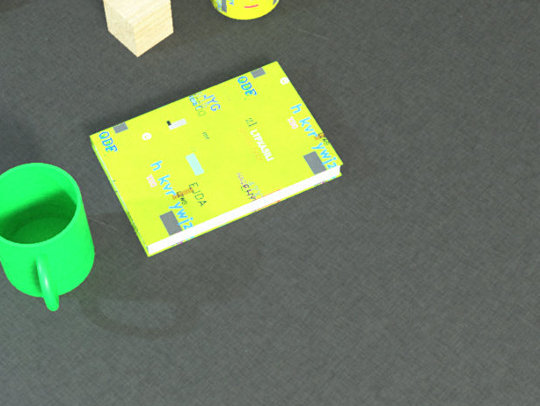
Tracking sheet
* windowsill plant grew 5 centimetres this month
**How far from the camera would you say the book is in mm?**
1098 millimeters

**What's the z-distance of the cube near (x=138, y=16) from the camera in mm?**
1155 millimeters

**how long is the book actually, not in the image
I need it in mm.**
208 millimeters

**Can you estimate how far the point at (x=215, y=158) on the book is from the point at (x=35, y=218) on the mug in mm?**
183 millimeters

